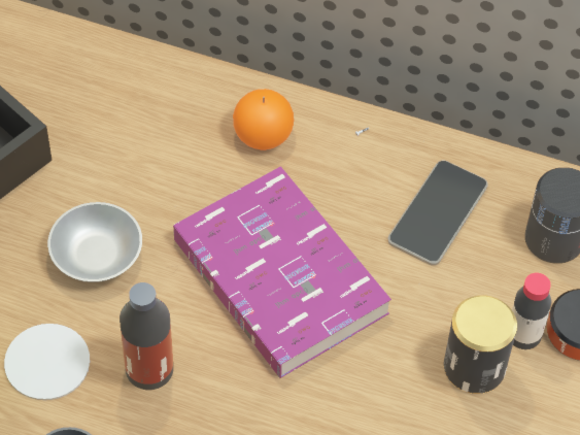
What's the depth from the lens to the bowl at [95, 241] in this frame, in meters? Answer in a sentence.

The distance between the lens and the bowl at [95, 241] is 2.14 m.

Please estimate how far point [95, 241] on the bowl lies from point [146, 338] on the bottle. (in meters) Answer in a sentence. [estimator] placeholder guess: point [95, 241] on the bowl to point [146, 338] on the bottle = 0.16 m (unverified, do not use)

Point [95, 241] on the bowl and point [146, 338] on the bottle are 0.25 m apart.

